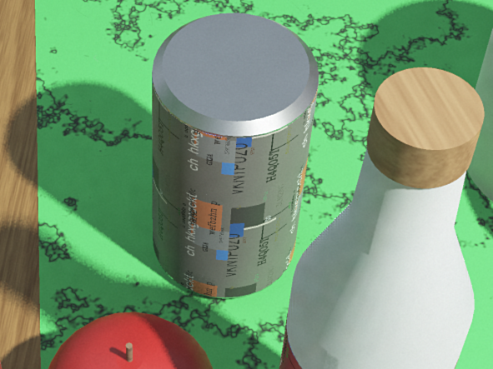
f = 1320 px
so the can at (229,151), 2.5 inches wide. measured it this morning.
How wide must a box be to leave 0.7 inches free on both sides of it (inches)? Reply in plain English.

That comes to 3.9 inches.

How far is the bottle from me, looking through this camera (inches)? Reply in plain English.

That's 15.7 inches.

